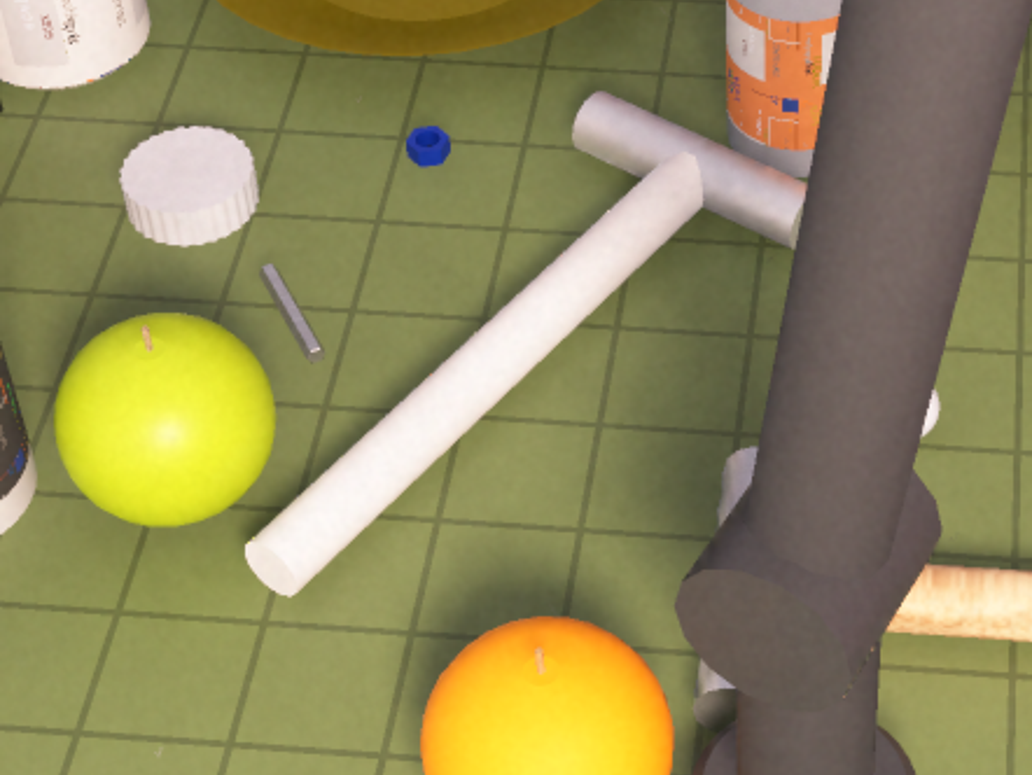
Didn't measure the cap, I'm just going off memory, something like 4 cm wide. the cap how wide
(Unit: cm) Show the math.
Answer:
Depth ≈ 105.9 cm
Opposite edges: (124, 199), (252, 174)
Size in pixels = sqrt((252 - 124)^2 + (199 - 174)^2) = 130 px
Focal length ≈ 2590 px
Real size = depth * size in pixels / focal length = 105.9 * 130 / 2590 = 5.3 cm
